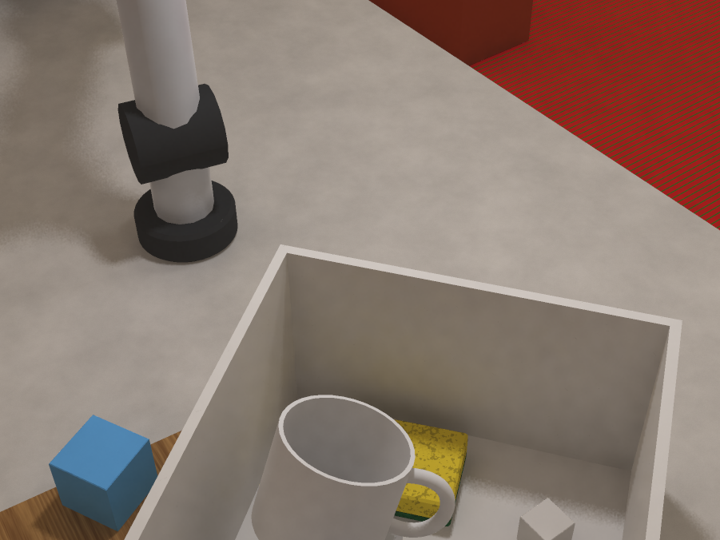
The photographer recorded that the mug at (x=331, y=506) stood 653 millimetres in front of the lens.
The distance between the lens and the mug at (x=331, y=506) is 653 millimetres.
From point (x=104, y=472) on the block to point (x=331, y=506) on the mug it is 229 millimetres.
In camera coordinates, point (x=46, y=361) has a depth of 963 millimetres.
